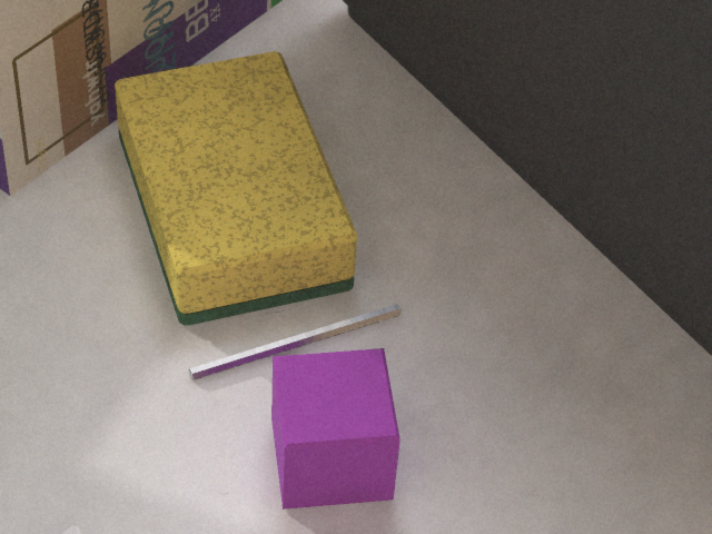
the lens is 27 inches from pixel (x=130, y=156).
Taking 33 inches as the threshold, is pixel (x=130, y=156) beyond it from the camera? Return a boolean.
False
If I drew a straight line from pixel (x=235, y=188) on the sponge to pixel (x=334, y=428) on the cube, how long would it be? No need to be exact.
4 inches.
